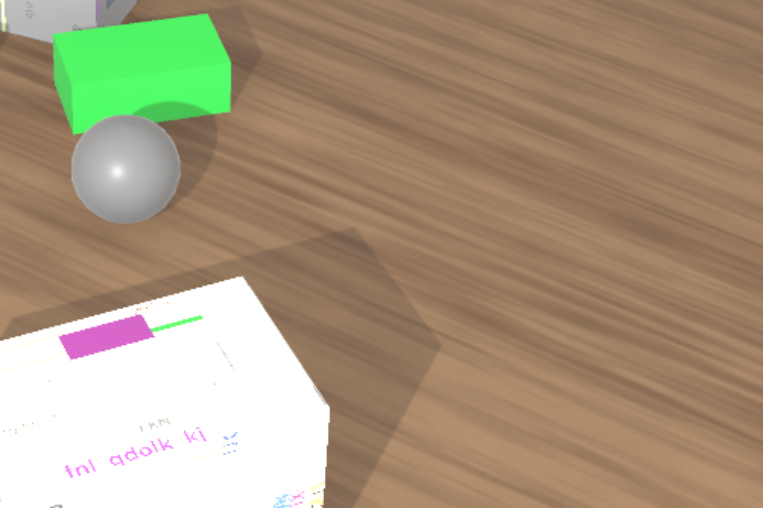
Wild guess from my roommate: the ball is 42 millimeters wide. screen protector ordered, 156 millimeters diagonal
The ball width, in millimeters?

39 millimeters.

